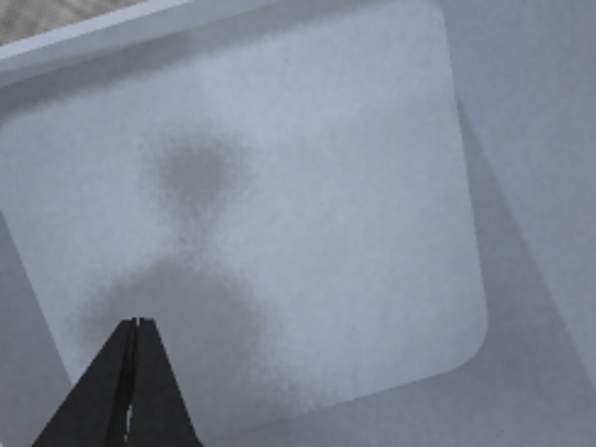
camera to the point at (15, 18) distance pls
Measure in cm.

18.4

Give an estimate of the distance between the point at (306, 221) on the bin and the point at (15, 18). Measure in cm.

16.2

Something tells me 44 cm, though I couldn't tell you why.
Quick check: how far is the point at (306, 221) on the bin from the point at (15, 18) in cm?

16.2

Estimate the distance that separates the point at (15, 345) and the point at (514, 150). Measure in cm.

22

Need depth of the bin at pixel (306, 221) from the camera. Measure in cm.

24.5

